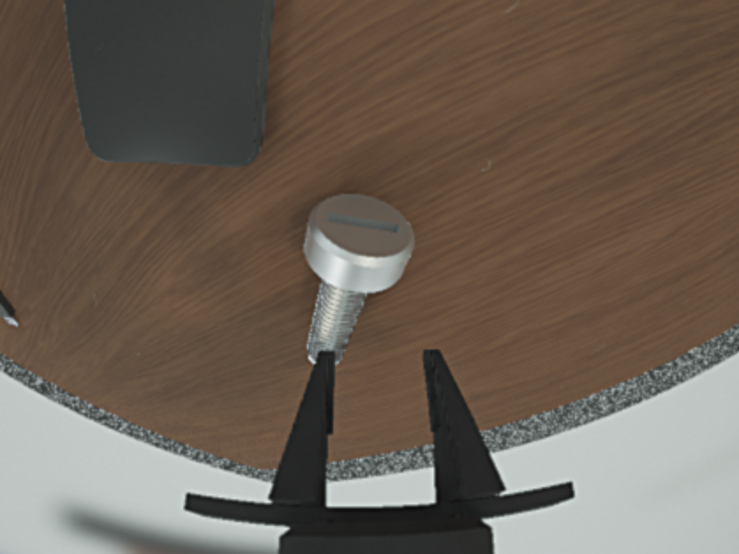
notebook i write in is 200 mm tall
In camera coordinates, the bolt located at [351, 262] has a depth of 111 mm.
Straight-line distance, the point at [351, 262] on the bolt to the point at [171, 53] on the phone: 87 mm.
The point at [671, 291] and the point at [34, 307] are 457 mm apart.
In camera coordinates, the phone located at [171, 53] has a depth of 82 mm.
